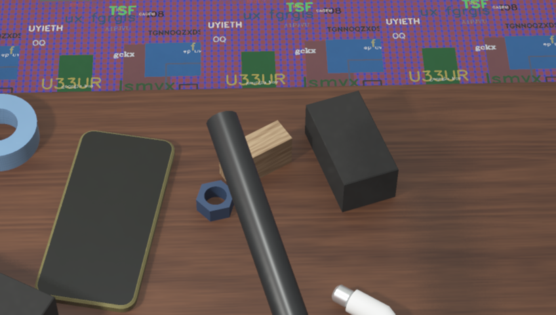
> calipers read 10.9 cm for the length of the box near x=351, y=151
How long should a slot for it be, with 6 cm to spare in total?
16.9 cm
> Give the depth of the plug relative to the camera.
134 cm
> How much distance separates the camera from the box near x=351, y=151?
141.1 cm
